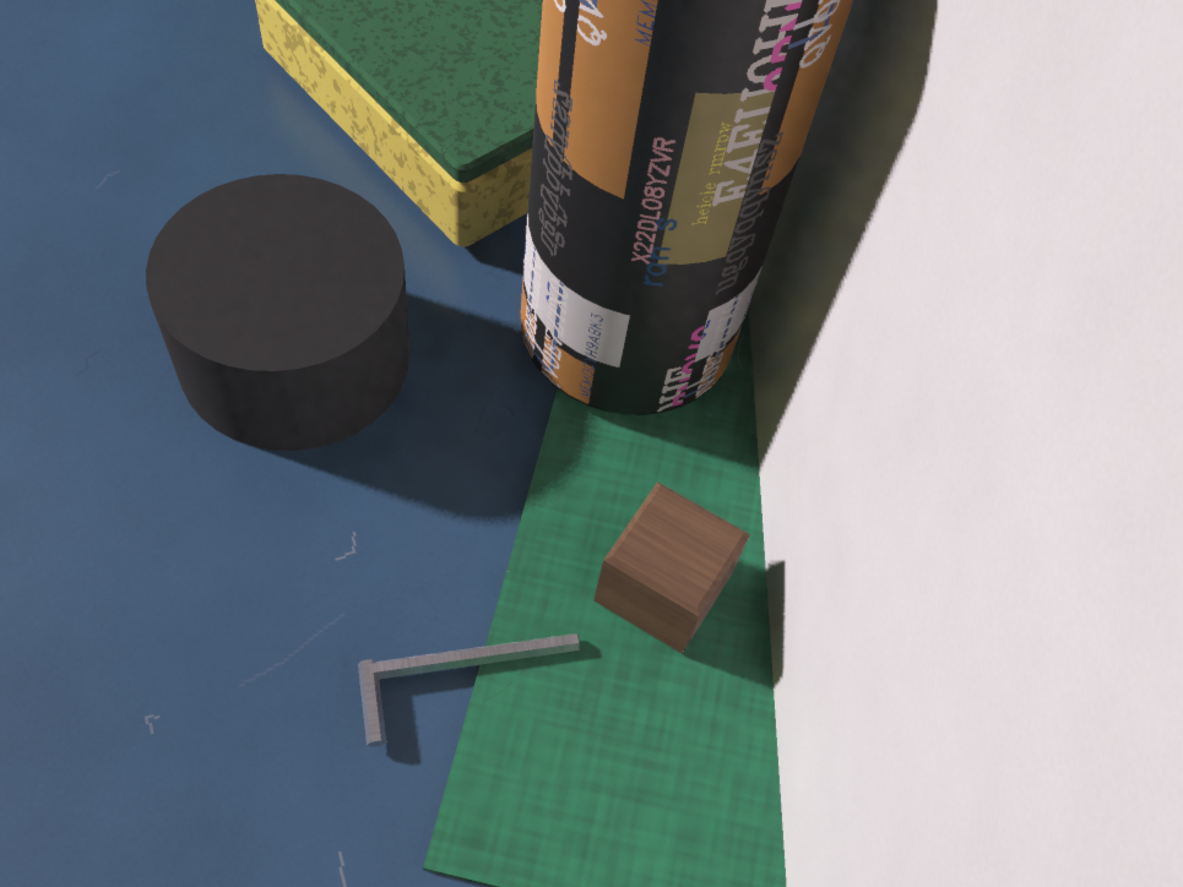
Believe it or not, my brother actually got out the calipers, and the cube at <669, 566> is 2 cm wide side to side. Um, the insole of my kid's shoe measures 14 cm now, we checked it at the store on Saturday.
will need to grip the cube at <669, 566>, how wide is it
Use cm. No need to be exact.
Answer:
2
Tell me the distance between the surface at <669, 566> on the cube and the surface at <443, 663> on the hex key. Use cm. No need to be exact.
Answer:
4
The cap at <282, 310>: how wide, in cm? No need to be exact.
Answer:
4
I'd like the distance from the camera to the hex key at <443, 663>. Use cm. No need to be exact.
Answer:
21
